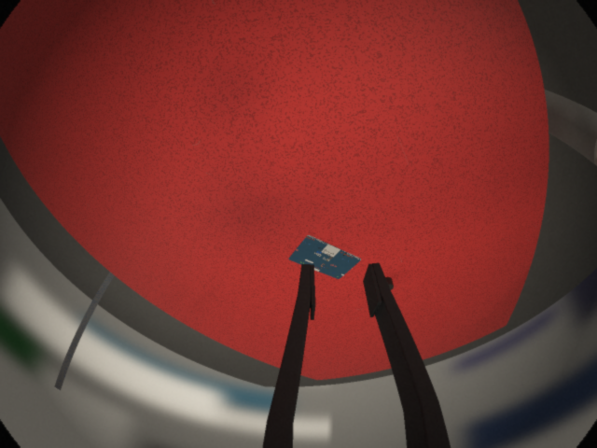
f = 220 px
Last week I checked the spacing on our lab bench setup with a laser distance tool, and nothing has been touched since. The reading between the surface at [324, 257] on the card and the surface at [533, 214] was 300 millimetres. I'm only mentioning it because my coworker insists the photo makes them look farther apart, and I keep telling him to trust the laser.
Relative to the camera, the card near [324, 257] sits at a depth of 245 millimetres.
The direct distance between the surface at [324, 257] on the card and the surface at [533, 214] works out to 300 millimetres.
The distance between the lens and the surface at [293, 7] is 98 millimetres.
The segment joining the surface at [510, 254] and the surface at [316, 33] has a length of 377 millimetres.
